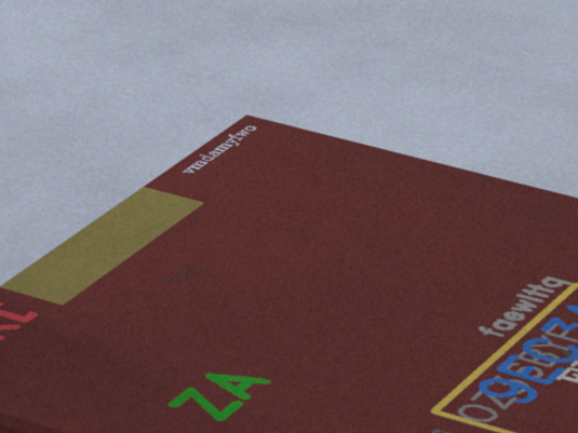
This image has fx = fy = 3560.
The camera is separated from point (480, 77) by 52 cm.
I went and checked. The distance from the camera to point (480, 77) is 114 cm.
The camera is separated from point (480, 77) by 114 cm.
